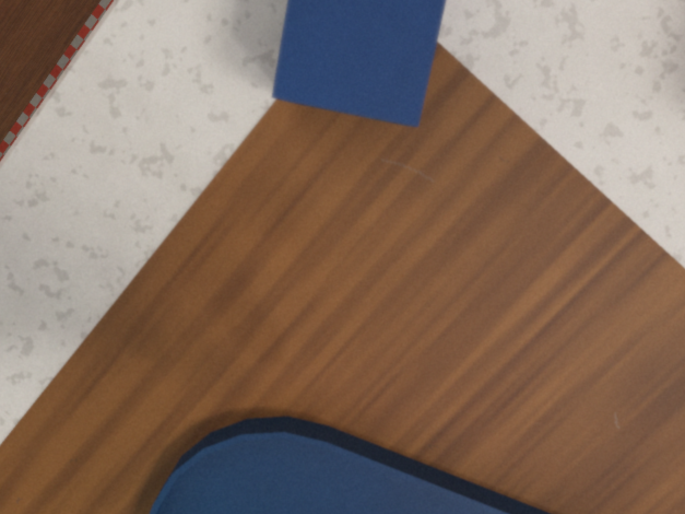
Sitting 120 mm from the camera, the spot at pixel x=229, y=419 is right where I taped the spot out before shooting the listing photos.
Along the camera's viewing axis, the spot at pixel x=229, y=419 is 120 mm out.
